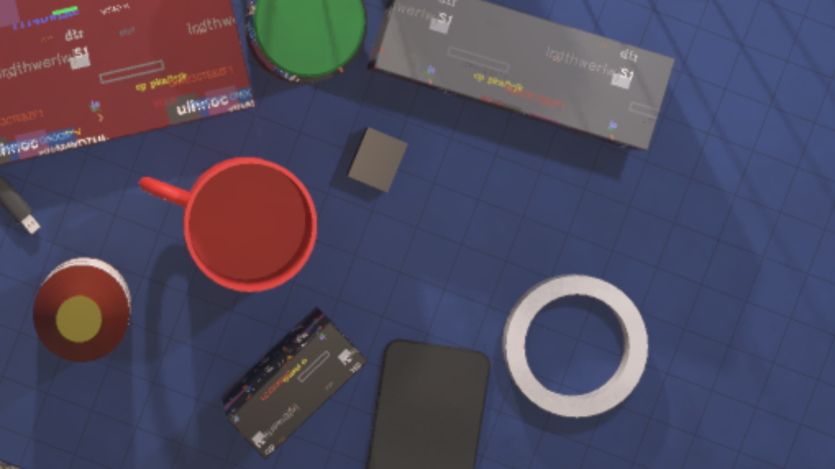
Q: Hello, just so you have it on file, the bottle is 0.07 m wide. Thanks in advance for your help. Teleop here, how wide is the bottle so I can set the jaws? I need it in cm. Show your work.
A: True size = 7.0 cm (given)
So the width is 7.0 cm.
